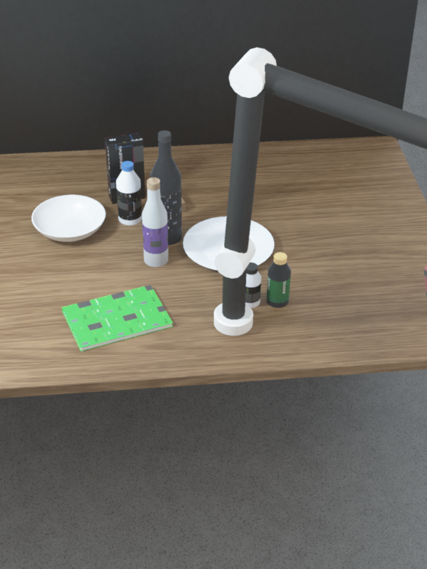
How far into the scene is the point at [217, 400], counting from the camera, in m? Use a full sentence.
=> The z-distance from the camera to the point at [217, 400] is 3.13 metres.
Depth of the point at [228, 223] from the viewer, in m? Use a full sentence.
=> The z-distance from the camera to the point at [228, 223] is 2.09 metres.
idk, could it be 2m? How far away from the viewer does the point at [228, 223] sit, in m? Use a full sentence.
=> The point at [228, 223] is at a depth of 2.09 metres.
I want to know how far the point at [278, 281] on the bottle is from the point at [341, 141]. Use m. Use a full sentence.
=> Measured point to point, the point at [278, 281] on the bottle and the point at [341, 141] are 0.78 metres apart.
